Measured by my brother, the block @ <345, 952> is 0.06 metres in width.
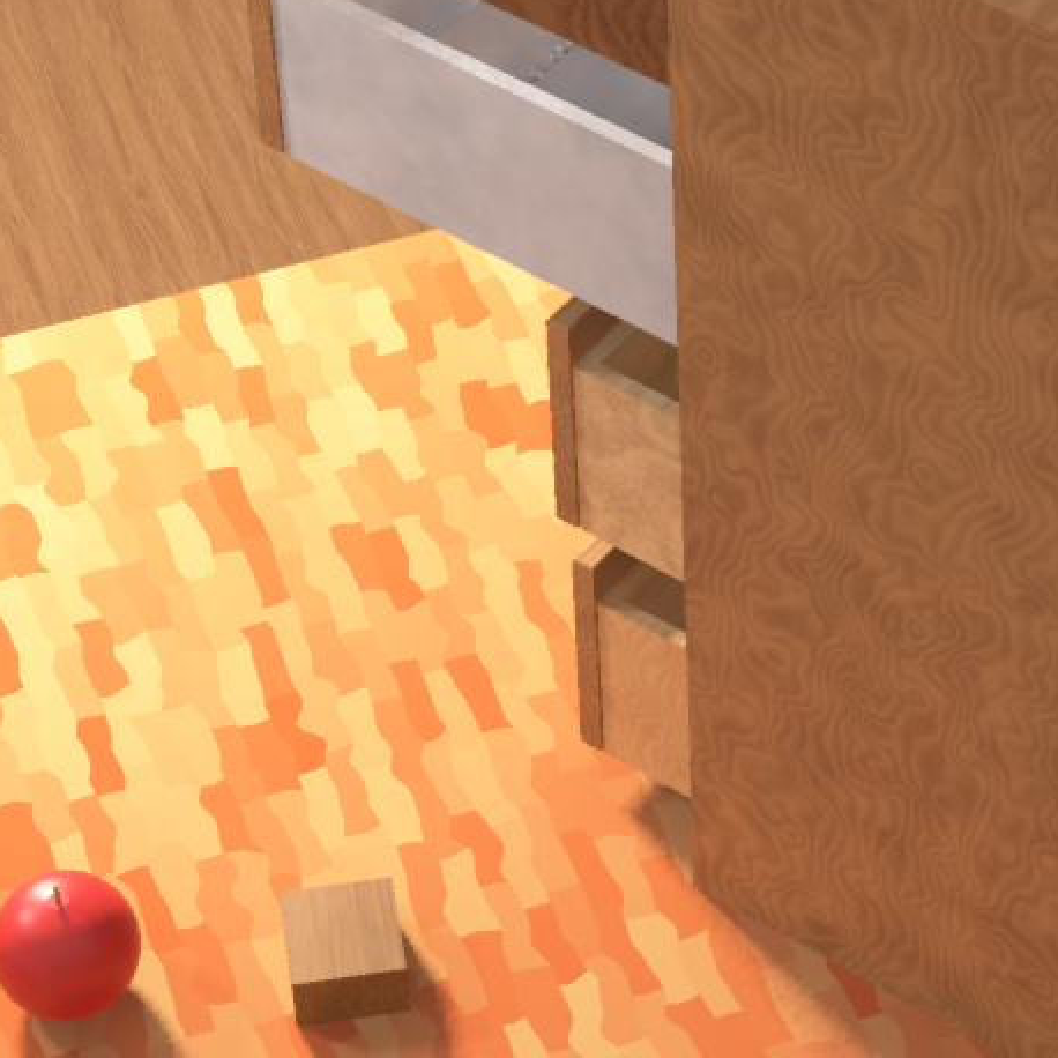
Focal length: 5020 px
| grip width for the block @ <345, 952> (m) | 0.06 |
